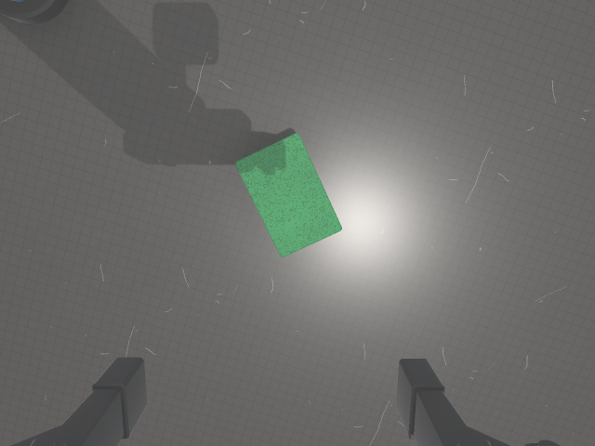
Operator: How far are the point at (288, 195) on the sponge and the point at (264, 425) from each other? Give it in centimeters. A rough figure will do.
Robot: ~29 cm
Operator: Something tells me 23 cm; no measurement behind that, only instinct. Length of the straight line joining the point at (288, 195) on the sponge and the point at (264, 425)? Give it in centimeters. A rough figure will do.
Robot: ~29 cm
